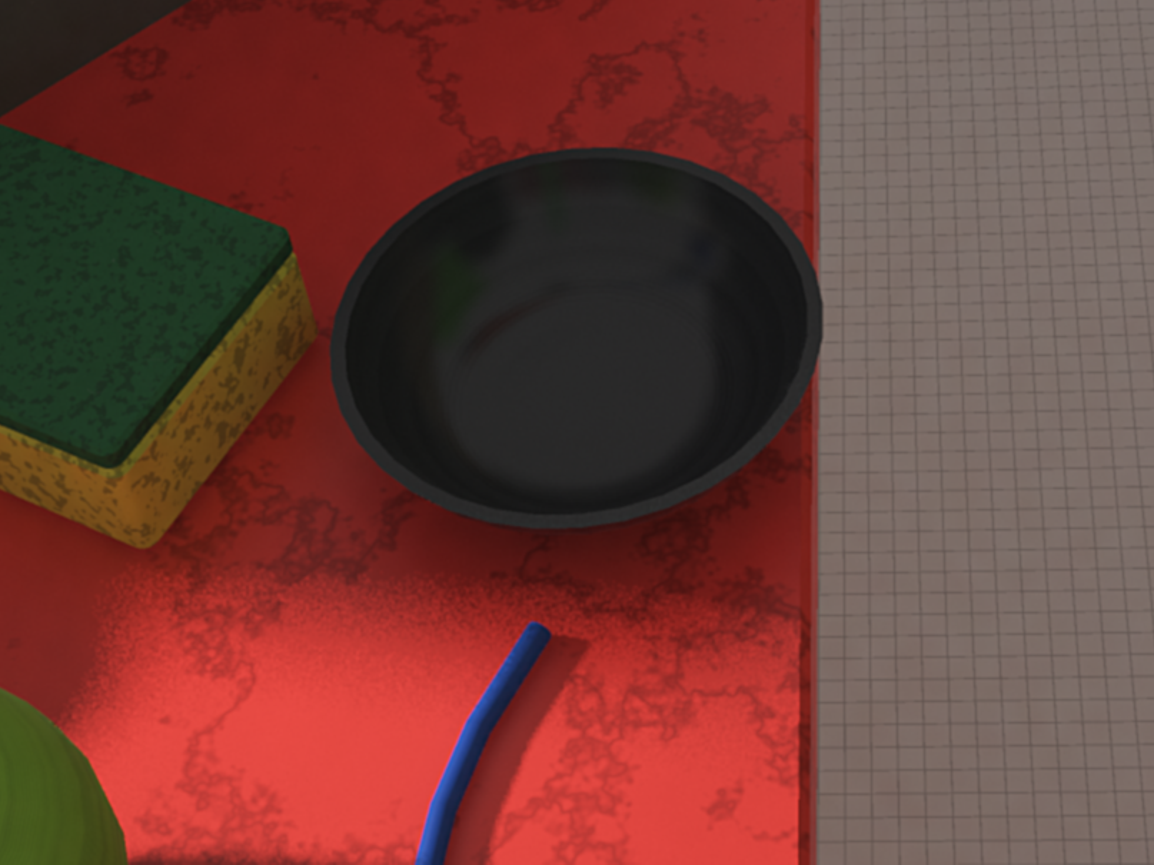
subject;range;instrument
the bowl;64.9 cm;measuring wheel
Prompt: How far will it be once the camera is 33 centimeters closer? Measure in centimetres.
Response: 31.9 centimeters

